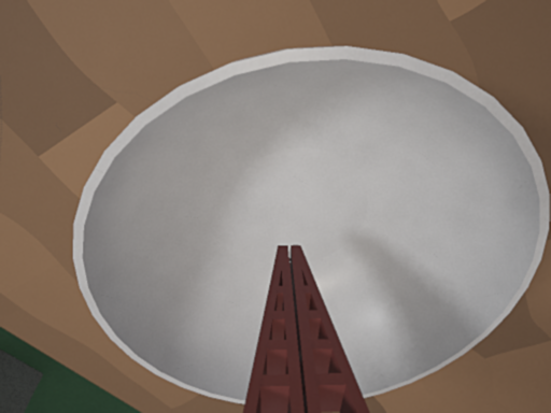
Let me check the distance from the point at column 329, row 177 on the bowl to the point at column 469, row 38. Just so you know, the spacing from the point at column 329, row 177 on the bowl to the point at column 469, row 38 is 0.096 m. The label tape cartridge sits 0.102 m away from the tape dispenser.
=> I'll go with the given 0.096 m.
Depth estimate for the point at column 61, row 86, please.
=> That's 0.182 m.
